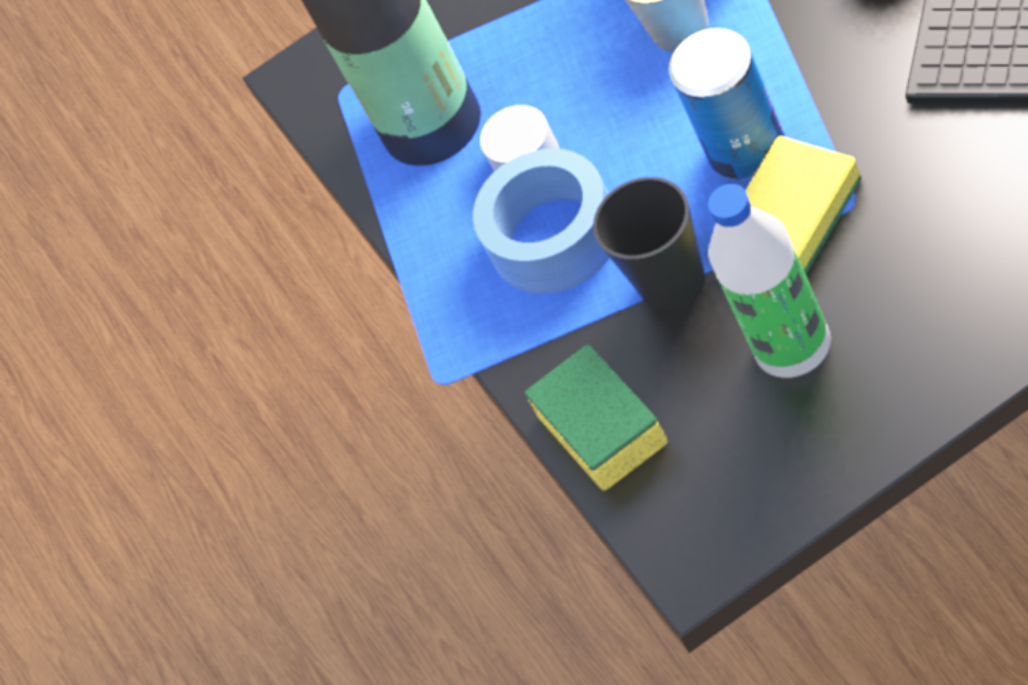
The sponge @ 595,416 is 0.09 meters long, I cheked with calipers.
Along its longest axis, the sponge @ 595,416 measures 0.09 meters.
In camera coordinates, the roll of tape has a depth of 2.56 meters.
